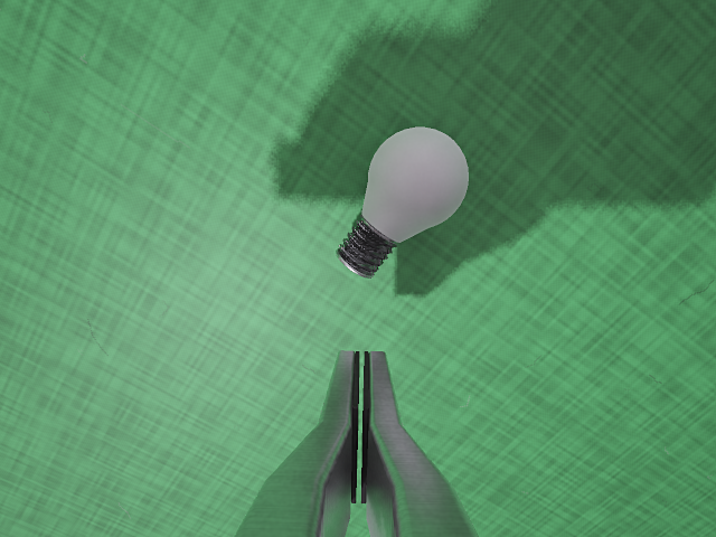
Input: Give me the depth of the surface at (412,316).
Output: 13.7 cm.
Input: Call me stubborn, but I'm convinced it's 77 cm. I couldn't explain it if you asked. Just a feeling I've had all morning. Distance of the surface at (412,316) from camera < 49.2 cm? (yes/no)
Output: Yes.
